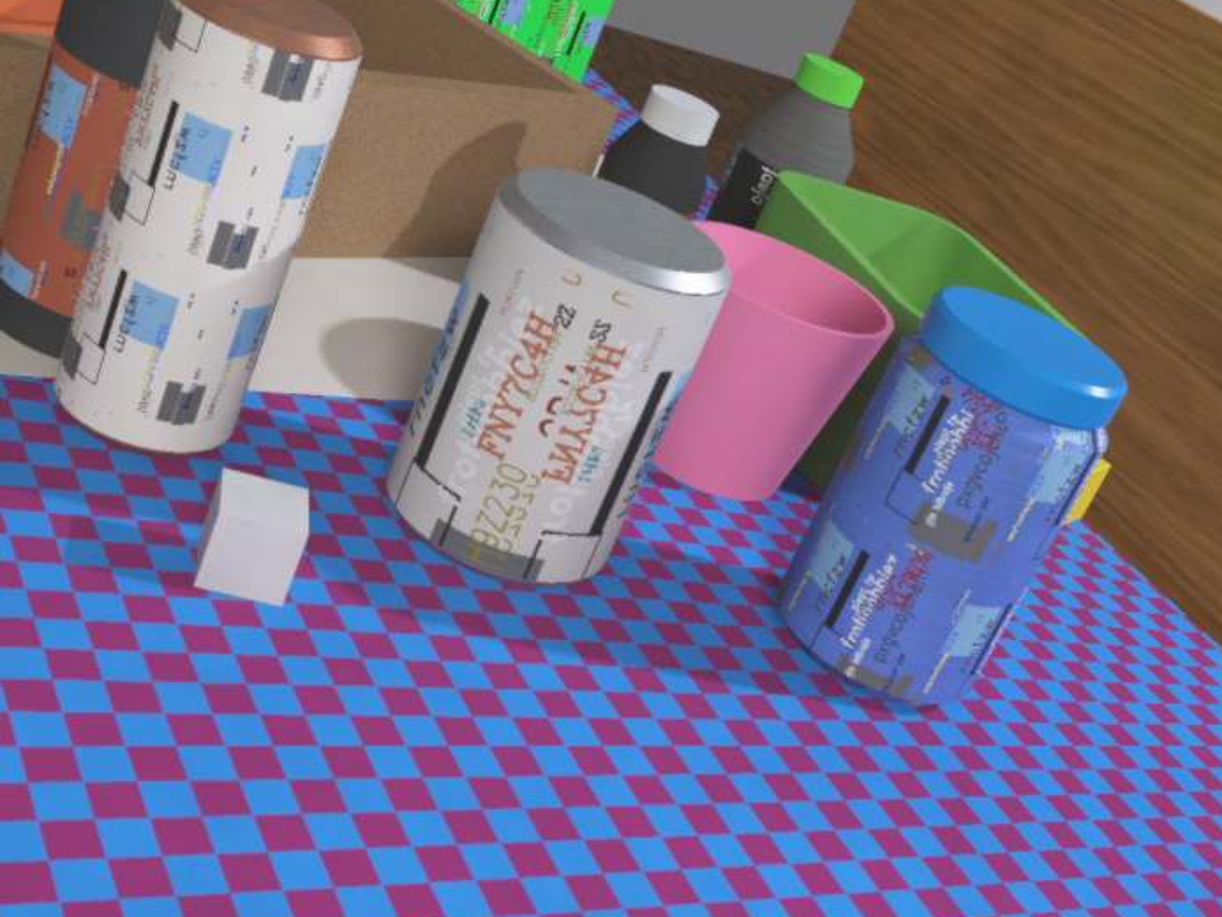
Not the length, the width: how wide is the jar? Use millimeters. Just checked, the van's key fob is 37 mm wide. 69 mm
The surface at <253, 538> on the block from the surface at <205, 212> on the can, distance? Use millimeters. 90 mm
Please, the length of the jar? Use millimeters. 133 mm
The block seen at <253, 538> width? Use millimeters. 27 mm
